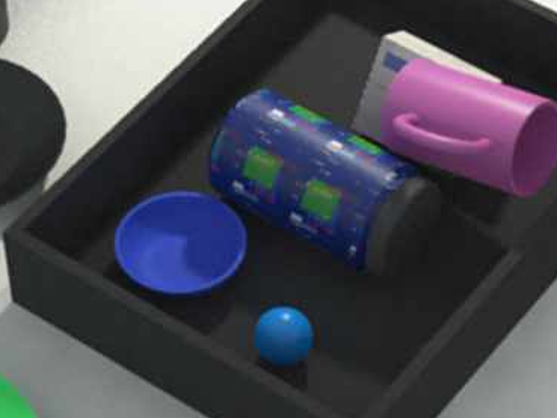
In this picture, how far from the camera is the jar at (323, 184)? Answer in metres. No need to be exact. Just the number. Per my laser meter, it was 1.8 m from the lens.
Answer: 1.8
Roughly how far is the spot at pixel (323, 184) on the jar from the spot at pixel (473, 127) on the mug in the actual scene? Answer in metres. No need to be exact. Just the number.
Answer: 0.1
